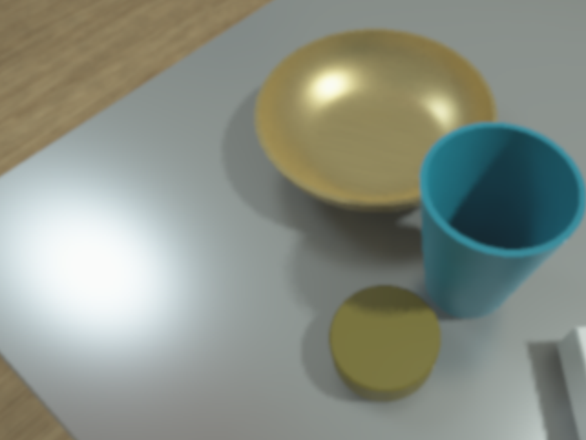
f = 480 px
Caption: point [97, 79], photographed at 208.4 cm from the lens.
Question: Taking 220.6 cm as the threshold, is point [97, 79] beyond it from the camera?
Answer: No

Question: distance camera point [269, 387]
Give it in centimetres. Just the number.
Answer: 34.9

